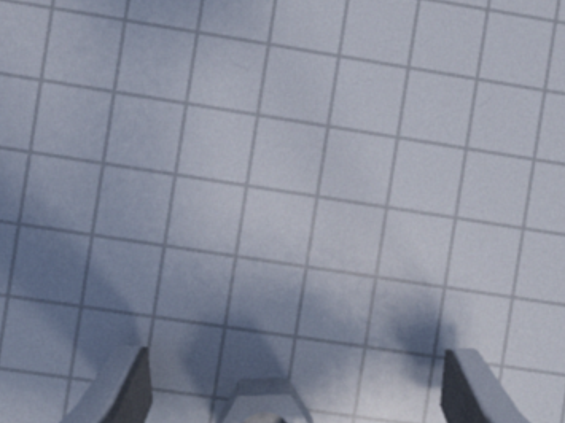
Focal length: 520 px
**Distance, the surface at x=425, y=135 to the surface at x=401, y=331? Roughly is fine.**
Around 6 cm.

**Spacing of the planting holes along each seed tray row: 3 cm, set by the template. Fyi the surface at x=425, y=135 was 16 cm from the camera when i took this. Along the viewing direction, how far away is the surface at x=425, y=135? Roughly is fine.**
16 cm, as you mentioned.

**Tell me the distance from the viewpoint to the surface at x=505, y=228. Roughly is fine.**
It's 16 cm away.

